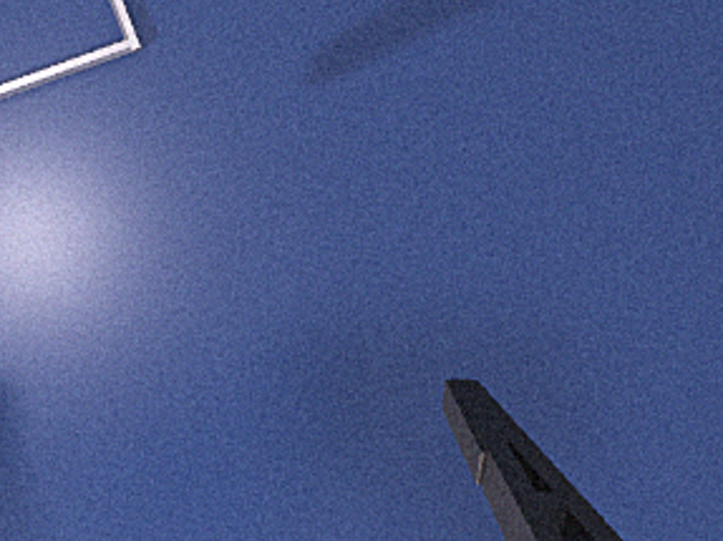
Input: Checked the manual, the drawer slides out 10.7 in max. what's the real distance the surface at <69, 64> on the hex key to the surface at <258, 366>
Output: The 3D distance between the surface at <69, 64> on the hex key and the surface at <258, 366> comes to 3.1 in.
